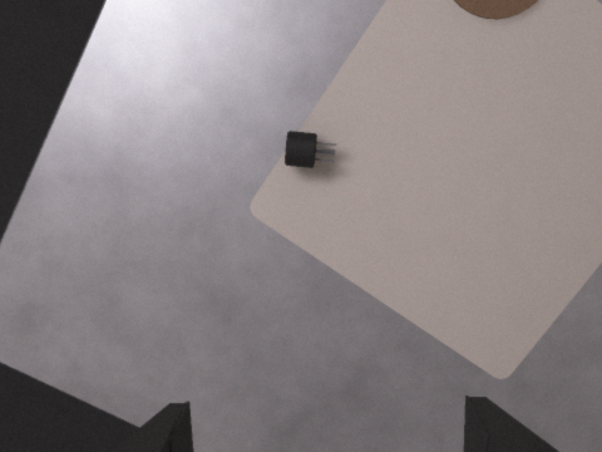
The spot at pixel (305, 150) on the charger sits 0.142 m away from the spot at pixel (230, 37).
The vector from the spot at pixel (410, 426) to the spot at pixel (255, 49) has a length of 0.452 m.
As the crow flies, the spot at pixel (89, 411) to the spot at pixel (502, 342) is 1.355 m.
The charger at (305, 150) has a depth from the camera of 0.525 m.
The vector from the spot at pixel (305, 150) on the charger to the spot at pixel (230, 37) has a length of 0.142 m.
